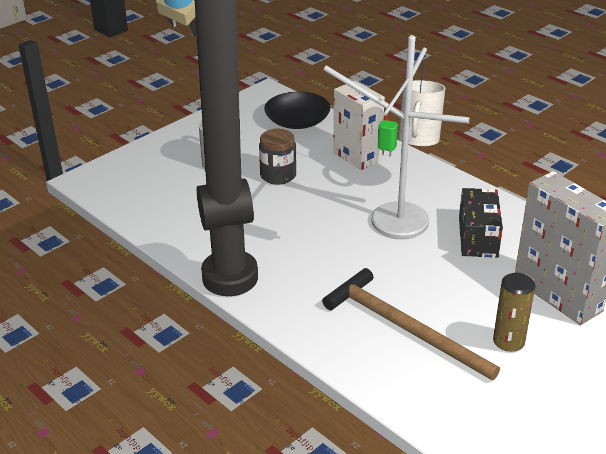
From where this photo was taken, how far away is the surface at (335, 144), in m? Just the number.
2.07
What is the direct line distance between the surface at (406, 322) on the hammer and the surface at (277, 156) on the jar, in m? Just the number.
0.51
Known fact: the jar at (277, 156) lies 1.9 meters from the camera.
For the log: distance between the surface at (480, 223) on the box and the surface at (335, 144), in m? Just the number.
0.43
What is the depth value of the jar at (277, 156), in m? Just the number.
1.9
